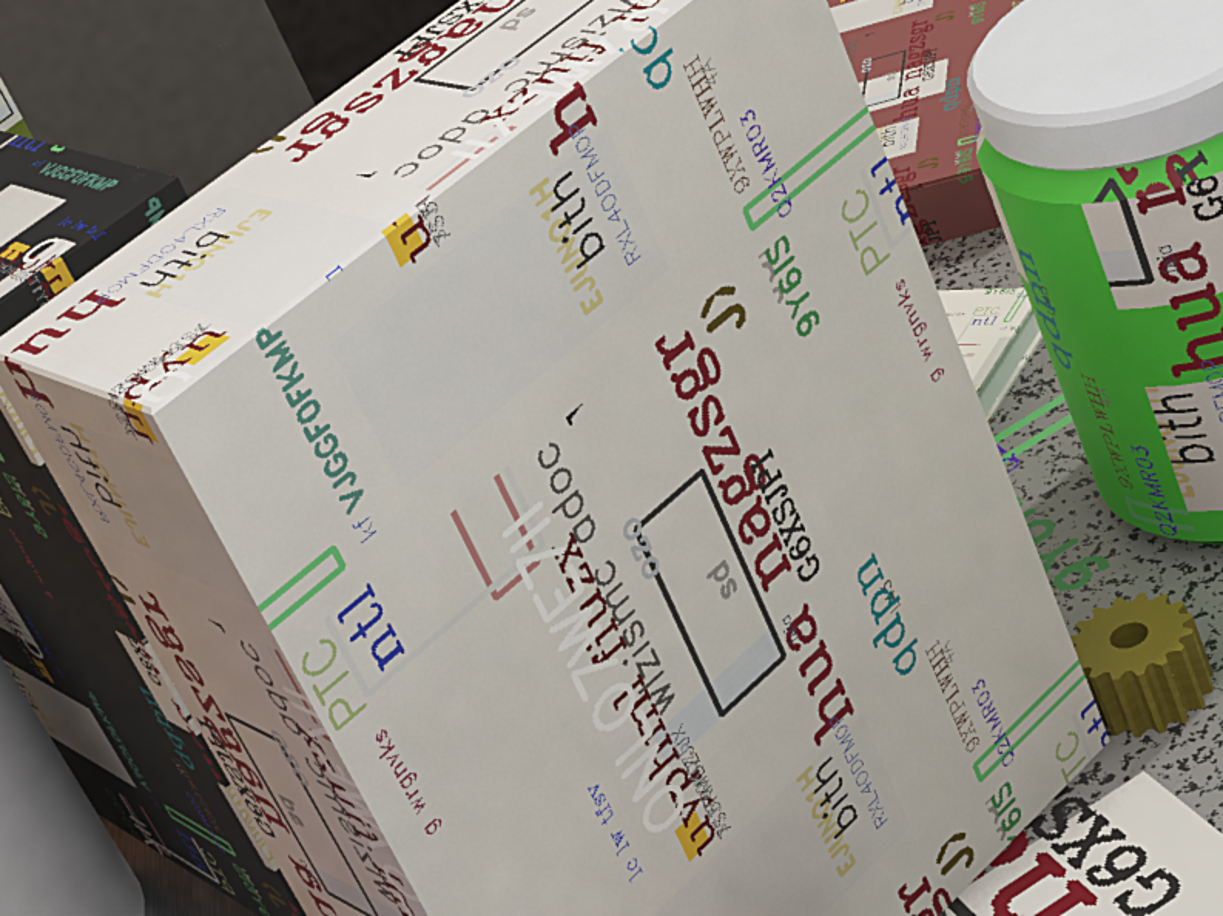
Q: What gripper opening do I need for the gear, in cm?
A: Approximately 2.6 cm
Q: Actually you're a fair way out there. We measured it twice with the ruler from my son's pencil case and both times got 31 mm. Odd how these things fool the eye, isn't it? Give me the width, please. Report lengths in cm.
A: 3.1 cm
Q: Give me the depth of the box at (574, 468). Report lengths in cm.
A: Approximately 63.8 cm
